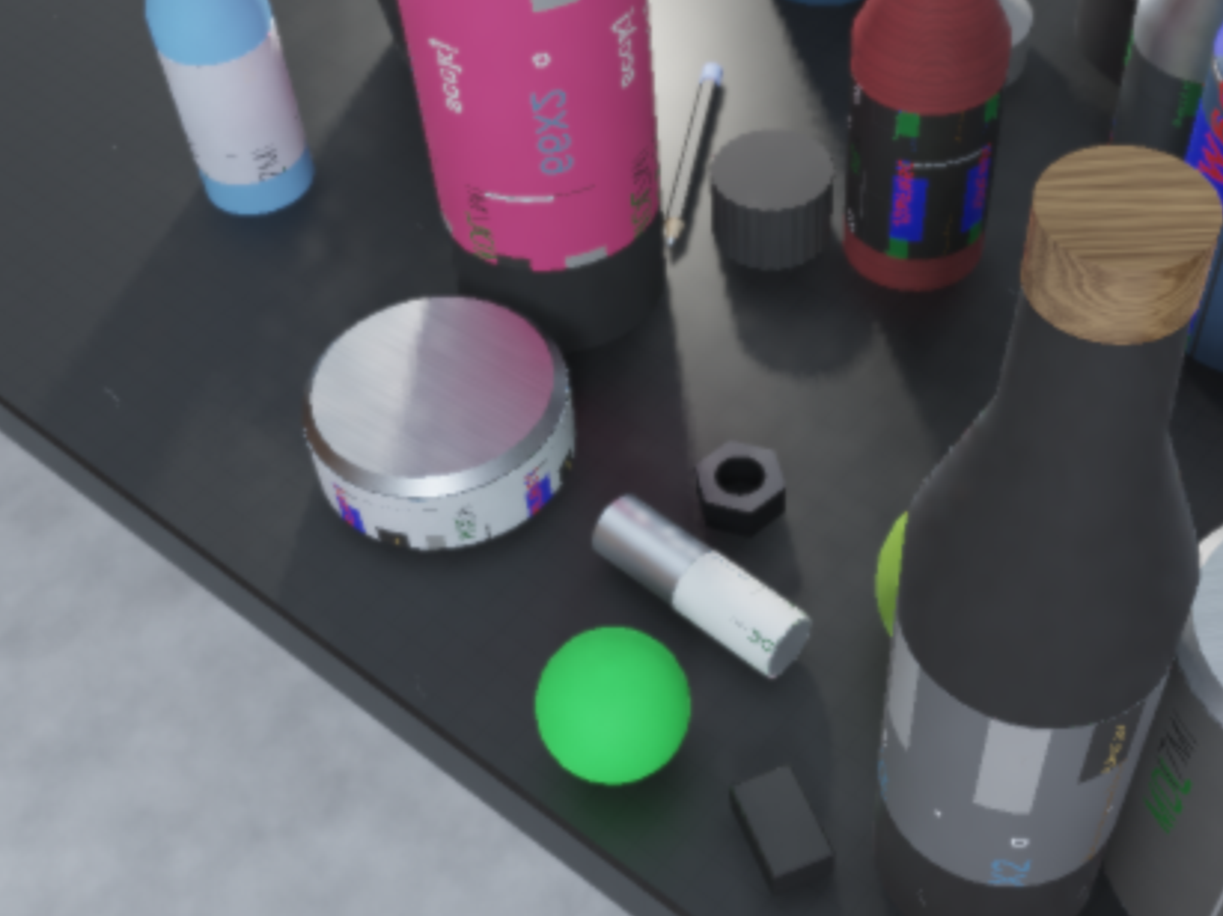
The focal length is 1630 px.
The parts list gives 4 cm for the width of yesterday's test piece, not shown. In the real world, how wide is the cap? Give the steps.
Distance ≈ 57.3 cm
Opposite edges: (712, 199), (831, 199)
Span in pixels = 831 - 712 = 119 px
Real span = distance · span in pixels / focal length = 57.3 · 119 / 1630 = 4.2 cm
